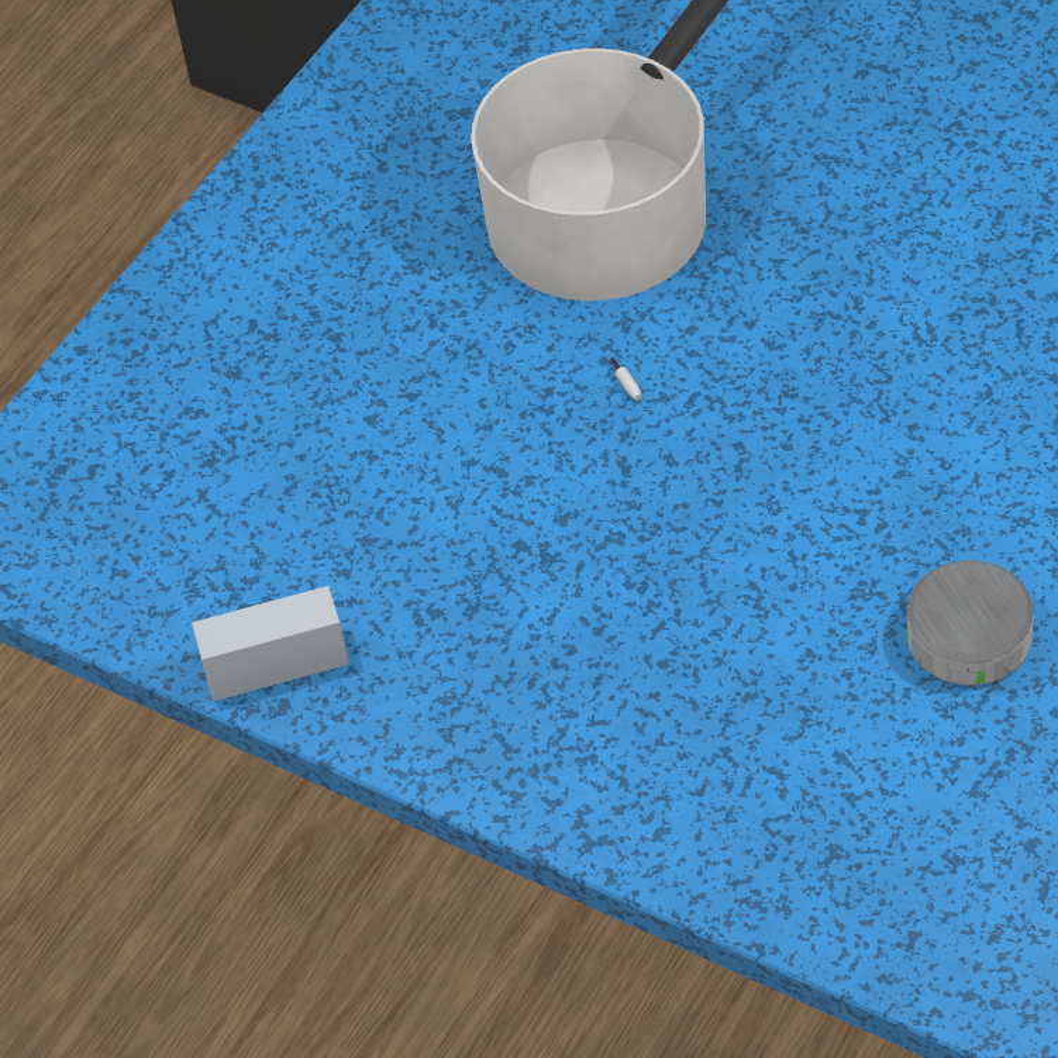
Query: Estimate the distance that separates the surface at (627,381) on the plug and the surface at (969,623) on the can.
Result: roughly 0.34 metres
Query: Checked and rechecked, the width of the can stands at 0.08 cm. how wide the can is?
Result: I think there's been a mix-up: it looks like 0.08 metres, not 0.08 cm.
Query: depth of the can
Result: roughly 2.2 metres
